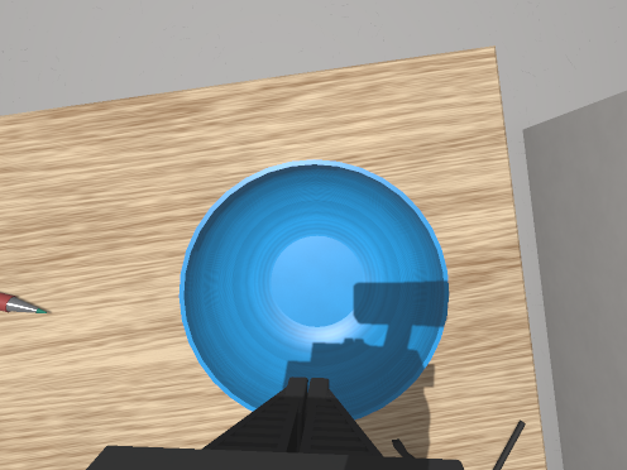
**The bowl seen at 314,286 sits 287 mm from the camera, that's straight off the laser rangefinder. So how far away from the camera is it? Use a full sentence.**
The range from the camera to the bowl seen at 314,286 is 287 mm.

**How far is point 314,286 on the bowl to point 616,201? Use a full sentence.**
As the crow flies, point 314,286 on the bowl to point 616,201 is 558 mm.

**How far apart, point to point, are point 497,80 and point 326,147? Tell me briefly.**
The distance from point 497,80 to point 326,147 is 109 mm.

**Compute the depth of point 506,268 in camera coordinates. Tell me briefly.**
Point 506,268 has a depth from the camera of 286 mm.

